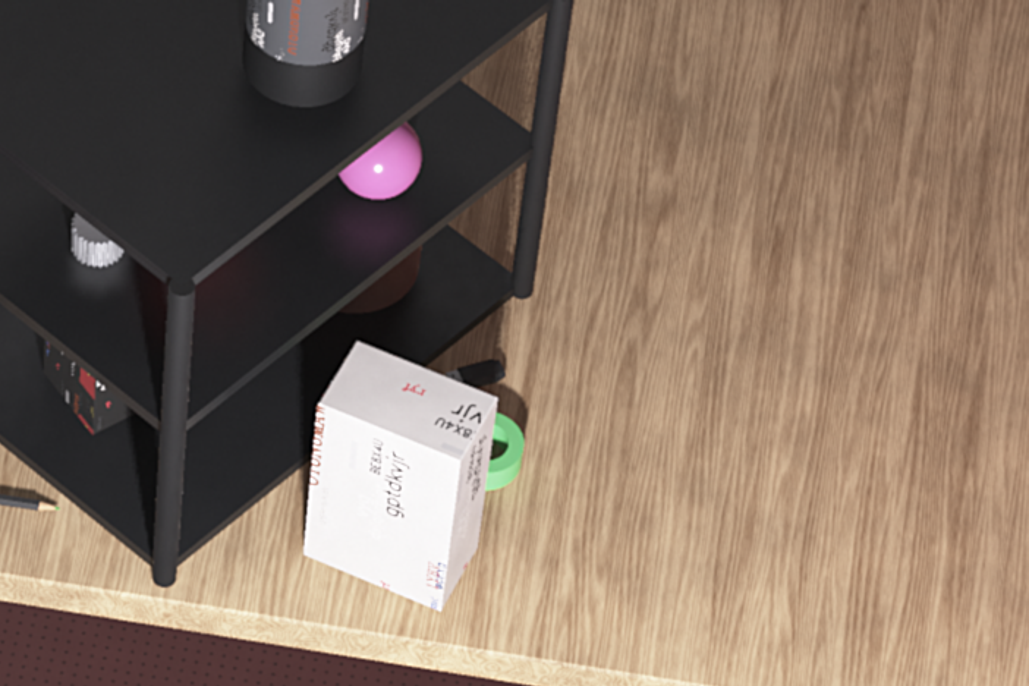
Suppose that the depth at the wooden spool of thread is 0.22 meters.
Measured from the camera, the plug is 3.8 meters away.
